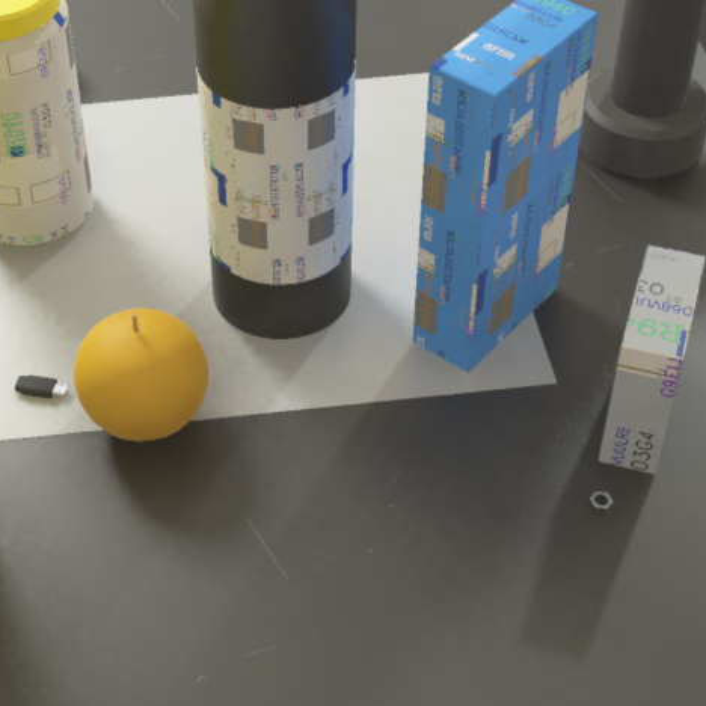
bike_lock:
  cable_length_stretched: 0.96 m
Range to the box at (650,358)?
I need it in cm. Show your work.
Real size ~ 10.6 cm
Opposite edges: (625, 467), (676, 251)
Size in the image = sqrt((676 - 625)**2 + (467 - 251)**2) = 222 px
Focal length ~ 1530 px
Depth = focal length * real size / size in the image = 1530 * 10.6 / 222 = 73.1 cm
